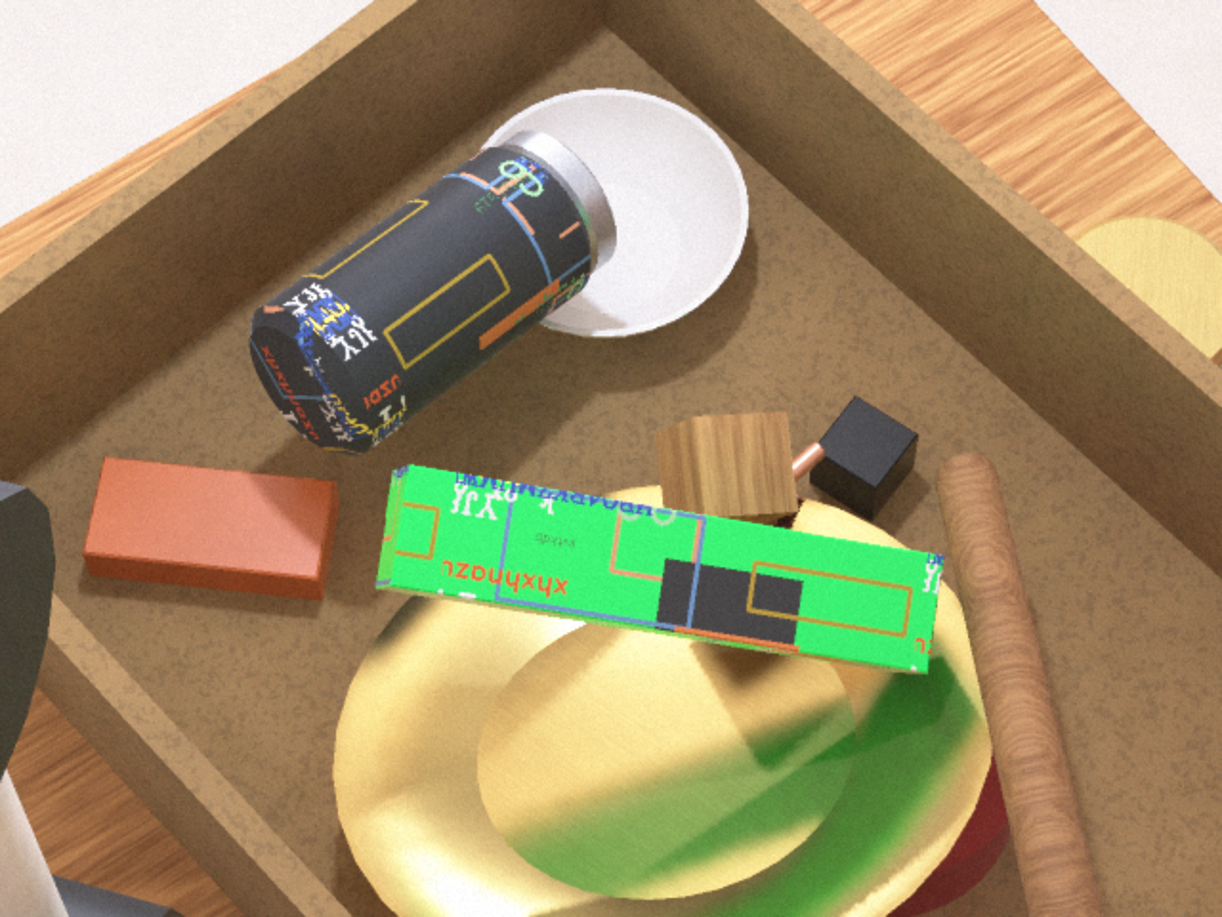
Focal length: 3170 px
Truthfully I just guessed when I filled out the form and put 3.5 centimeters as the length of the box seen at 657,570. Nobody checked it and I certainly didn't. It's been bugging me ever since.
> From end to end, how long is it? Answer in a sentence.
I'd say 20.7 centimeters.
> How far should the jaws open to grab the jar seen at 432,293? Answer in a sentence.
It's about 7 centimeters across.
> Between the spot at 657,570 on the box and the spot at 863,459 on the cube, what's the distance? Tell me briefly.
Looks like 17.3 centimeters.
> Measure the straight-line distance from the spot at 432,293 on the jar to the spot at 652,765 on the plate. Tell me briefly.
Straight line: 20.5 centimeters.
